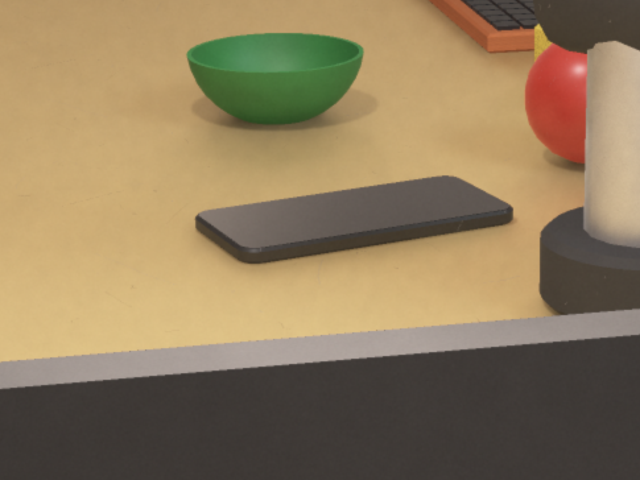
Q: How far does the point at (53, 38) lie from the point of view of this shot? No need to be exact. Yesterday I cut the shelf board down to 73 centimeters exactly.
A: approximately 158 centimeters
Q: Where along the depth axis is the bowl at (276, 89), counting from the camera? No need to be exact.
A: approximately 130 centimeters
